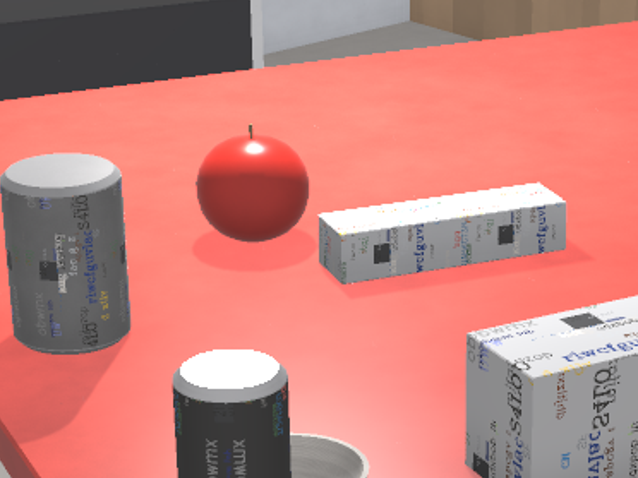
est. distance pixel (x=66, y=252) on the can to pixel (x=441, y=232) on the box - 0.28 m.
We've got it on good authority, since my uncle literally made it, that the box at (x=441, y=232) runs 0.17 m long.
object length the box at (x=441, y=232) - 0.17 m.
